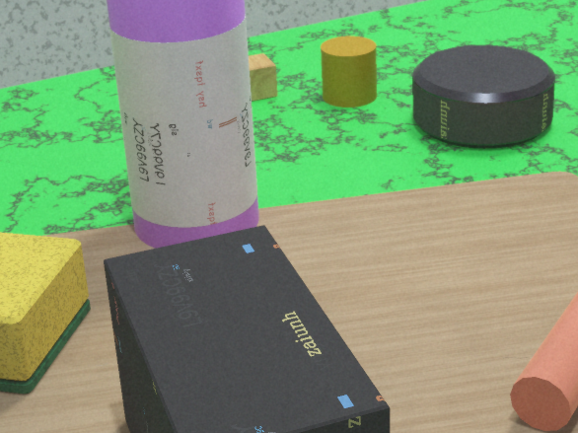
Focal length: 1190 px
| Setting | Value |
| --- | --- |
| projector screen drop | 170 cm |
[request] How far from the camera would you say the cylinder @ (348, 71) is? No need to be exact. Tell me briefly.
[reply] 74 cm.
